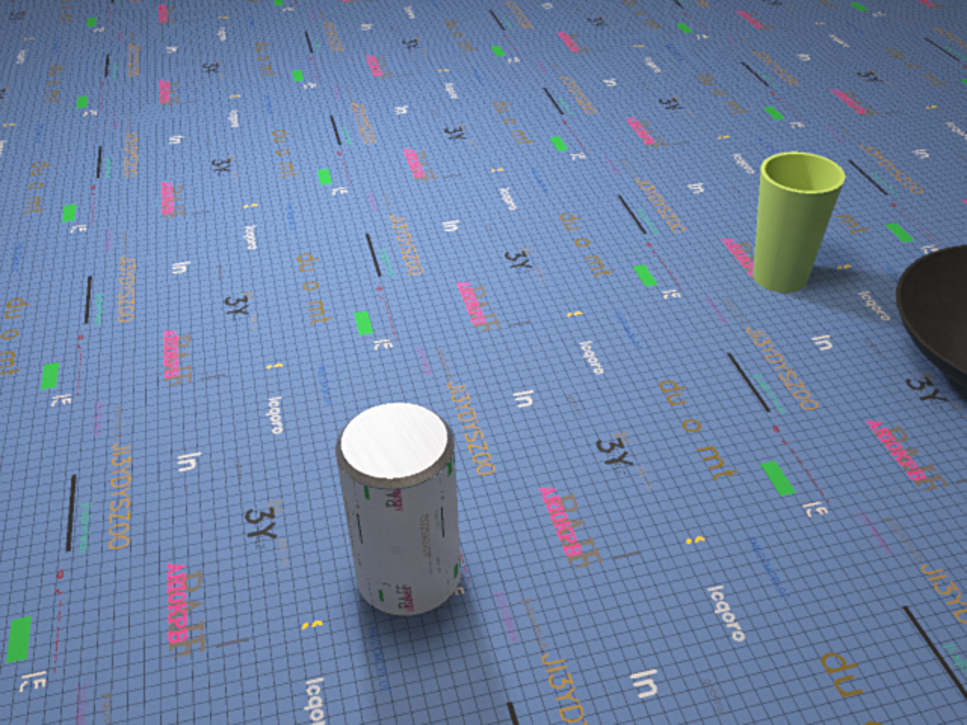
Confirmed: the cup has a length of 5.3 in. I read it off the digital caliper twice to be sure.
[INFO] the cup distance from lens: 36.9 in.
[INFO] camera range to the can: 25 in.
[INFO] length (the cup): 5.3 in.
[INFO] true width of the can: 2.9 in.
